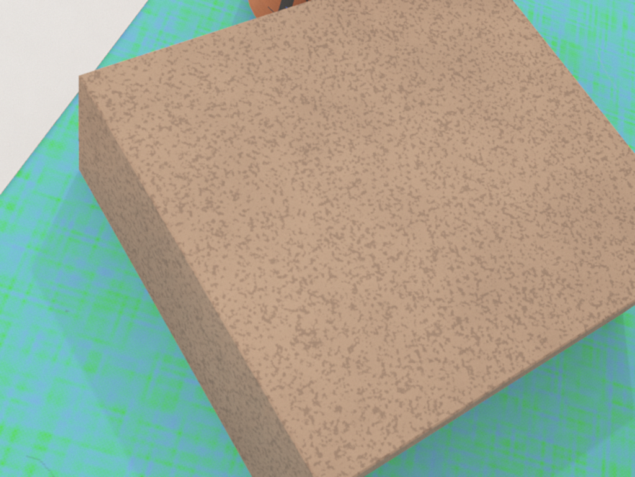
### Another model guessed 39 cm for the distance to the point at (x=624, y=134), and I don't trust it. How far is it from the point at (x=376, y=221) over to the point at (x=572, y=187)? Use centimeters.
10cm

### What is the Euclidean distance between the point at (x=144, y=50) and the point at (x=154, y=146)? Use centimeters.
13.5cm

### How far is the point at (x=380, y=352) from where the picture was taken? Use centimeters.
33.2cm

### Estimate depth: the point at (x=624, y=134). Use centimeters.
52.4cm

